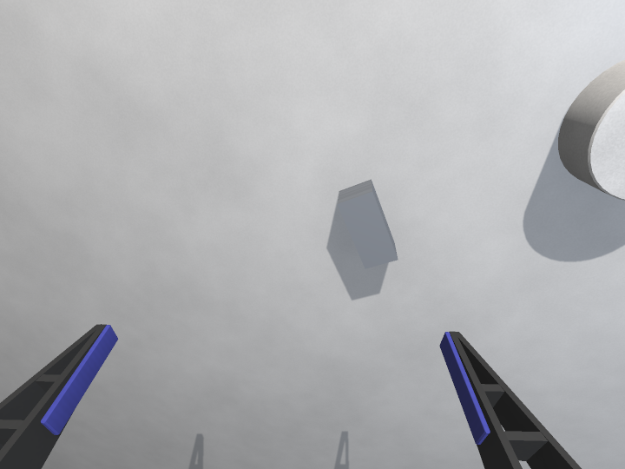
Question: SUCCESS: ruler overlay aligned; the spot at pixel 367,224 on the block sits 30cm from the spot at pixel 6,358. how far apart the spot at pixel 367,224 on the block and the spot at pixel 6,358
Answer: Using the given value, 30cm.

